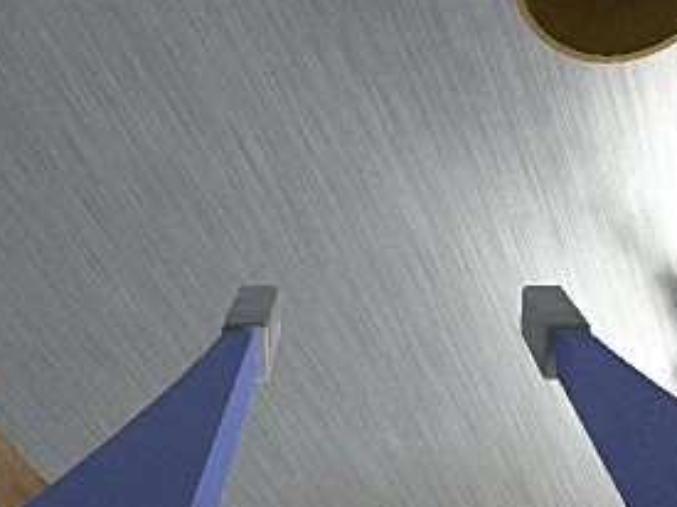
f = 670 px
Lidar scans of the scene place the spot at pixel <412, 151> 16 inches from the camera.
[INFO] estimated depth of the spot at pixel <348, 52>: 15 inches
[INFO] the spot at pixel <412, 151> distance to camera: 16 inches
